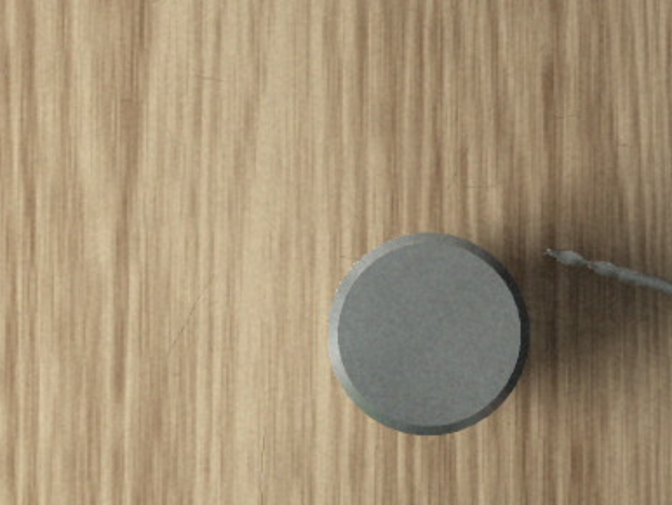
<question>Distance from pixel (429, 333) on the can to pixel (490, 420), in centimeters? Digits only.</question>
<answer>12.5</answer>
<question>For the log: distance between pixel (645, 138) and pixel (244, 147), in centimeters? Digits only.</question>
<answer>19.6</answer>
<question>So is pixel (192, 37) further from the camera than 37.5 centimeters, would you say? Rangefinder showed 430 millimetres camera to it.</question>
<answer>yep</answer>
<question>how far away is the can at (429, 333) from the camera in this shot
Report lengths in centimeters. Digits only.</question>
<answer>30.6</answer>
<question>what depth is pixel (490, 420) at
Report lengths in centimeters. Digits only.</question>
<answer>41.2</answer>
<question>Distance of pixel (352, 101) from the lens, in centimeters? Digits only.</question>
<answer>42.5</answer>
